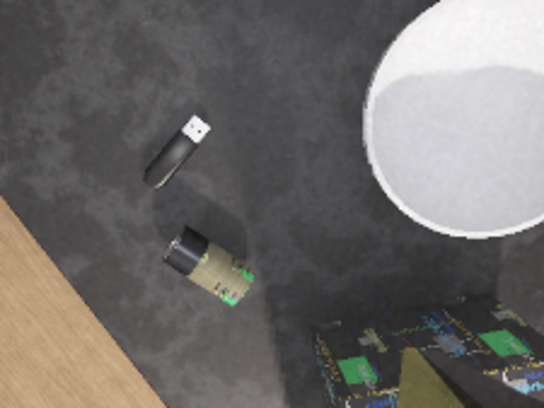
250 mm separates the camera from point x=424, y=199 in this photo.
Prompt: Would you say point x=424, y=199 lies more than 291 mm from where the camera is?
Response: no

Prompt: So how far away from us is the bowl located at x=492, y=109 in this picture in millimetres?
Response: 261

